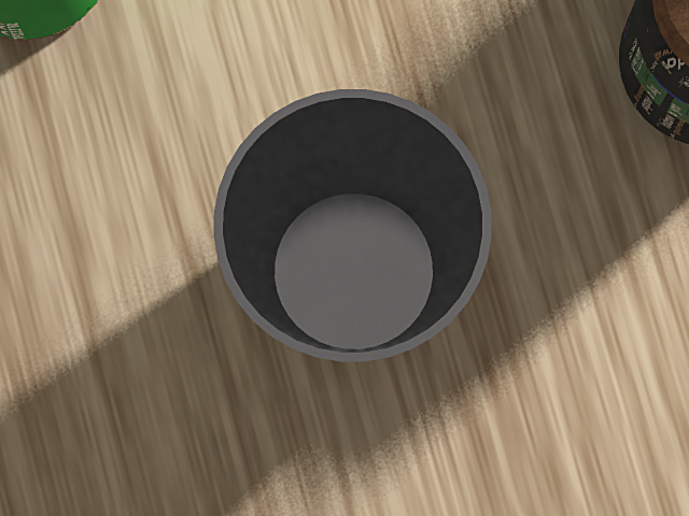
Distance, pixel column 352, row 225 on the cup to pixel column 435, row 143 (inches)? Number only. 3.3
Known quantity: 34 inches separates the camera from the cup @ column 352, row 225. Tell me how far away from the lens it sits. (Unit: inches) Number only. 34
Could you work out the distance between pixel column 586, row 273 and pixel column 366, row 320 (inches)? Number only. 3.2
